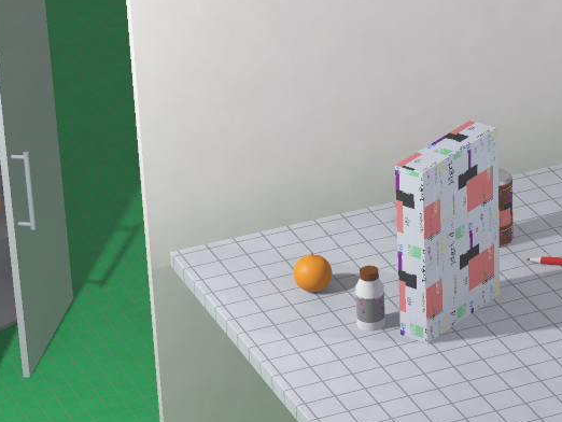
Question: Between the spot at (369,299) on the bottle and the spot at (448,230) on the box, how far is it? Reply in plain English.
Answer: Taking depth into account, the spot at (448,230) on the box and the spot at (369,299) on the bottle are 0.17 m apart.

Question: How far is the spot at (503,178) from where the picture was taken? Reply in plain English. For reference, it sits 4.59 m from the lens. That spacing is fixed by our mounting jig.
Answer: The camera depth at the spot at (503,178) is 4.59 m.

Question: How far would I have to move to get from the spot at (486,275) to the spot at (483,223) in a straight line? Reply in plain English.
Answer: The vector from the spot at (486,275) to the spot at (483,223) has a length of 0.1 m.

